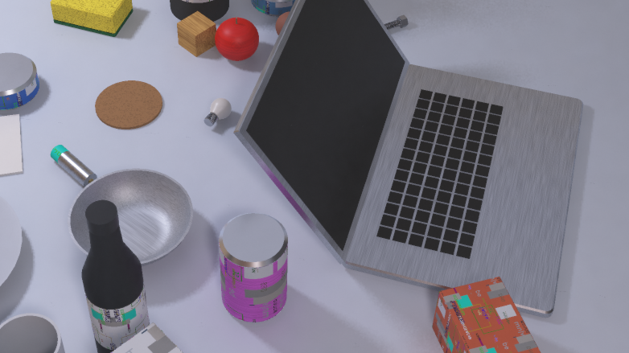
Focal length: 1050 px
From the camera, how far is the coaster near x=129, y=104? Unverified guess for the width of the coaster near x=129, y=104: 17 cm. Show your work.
Physical span: about 9.0 cm
Endpoints: (95, 104), (162, 104)
Apparent span = 162 - 95 = 67 px
Distance from the camera = focal length * physical span / apparent span = 1050 * 9.0 / 67 = 141.0 cm
